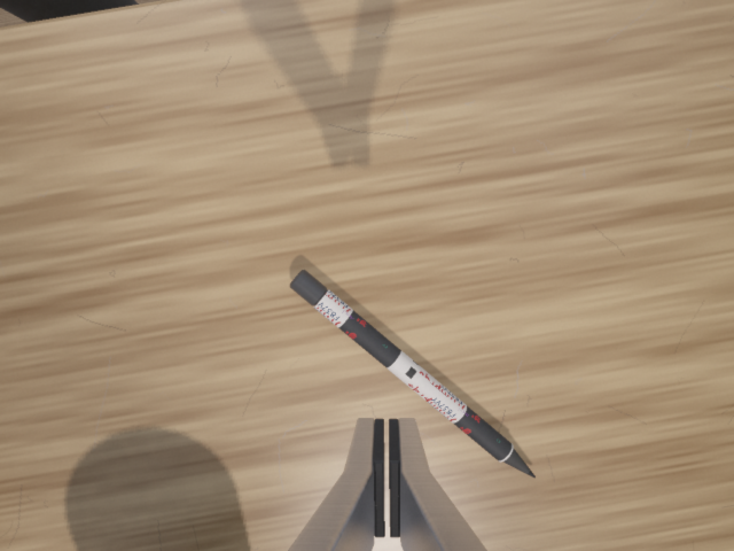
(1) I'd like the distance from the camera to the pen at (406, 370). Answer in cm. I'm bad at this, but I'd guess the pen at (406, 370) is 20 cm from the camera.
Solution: About 24 cm.
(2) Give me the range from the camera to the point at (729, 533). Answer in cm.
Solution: Estimated at 26 cm.
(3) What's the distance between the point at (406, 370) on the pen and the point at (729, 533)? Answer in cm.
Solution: It's about 18 cm.
